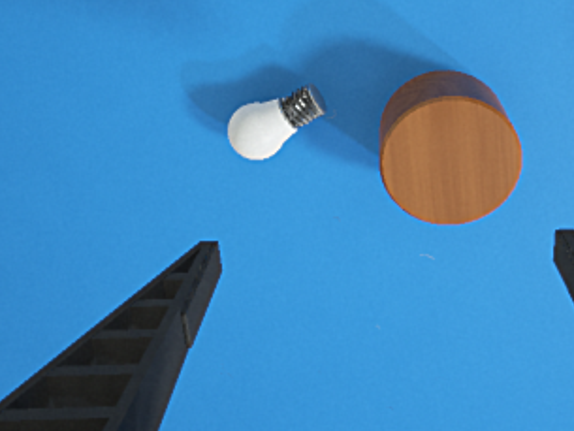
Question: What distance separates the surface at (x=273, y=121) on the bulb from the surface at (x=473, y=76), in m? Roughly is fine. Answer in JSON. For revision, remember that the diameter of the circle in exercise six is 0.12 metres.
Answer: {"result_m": 0.07}

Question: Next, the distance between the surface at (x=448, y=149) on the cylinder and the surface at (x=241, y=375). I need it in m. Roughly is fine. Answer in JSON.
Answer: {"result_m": 0.15}

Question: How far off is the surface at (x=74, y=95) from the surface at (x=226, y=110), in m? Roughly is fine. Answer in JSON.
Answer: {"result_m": 0.05}

